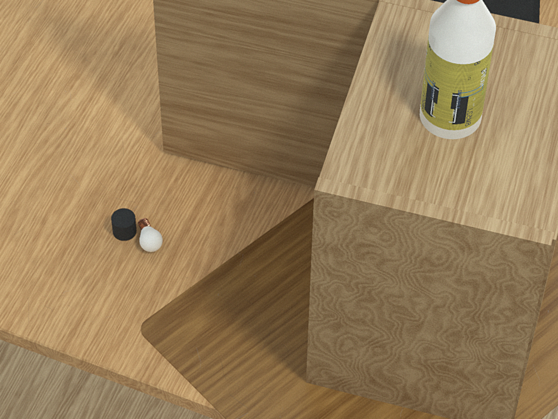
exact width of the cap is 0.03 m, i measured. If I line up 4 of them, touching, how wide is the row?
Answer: 0.12 m
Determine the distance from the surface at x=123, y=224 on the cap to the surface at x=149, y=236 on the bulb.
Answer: 0.04 m
